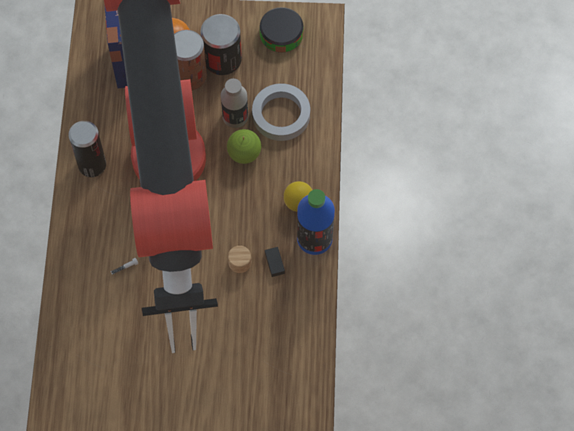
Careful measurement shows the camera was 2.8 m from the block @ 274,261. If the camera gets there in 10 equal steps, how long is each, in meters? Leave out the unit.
0.28
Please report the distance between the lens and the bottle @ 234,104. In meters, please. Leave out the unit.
2.85
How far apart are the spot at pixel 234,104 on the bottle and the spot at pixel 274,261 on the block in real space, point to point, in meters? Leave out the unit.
0.32
